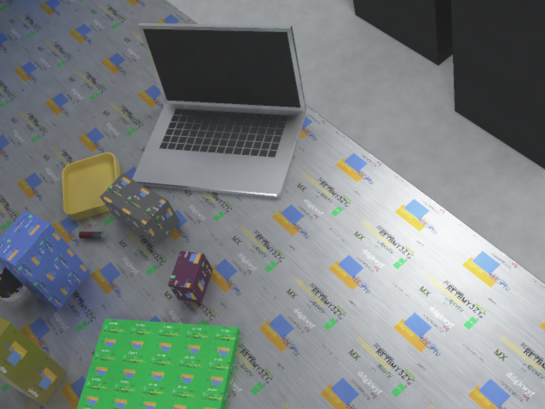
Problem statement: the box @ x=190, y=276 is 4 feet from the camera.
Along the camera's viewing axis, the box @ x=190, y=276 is 4 feet out.
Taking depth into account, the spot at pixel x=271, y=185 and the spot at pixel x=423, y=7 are 4 feet apart.
